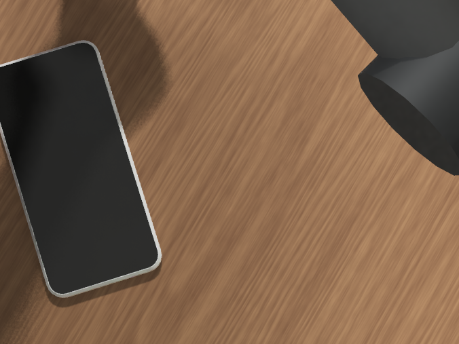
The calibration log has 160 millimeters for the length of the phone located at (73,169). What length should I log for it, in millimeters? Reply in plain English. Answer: 160 millimeters end to end.
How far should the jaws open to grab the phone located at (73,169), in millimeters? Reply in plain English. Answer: 78 millimeters
